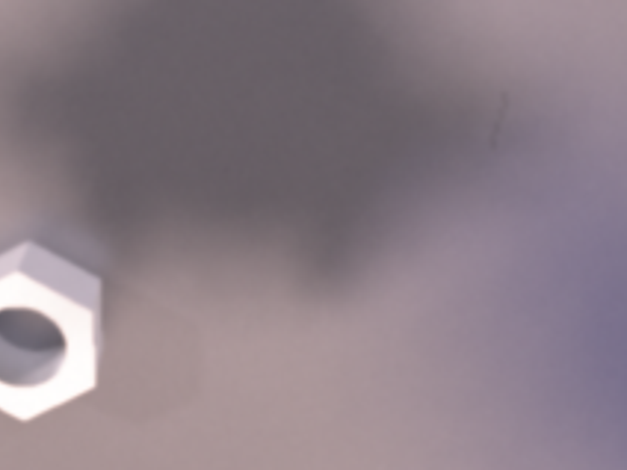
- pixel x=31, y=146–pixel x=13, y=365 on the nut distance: 1in
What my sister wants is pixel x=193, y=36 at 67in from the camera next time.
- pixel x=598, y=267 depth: 5.9in
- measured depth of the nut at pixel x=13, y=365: 5.8in
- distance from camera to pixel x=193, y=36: 5.3in
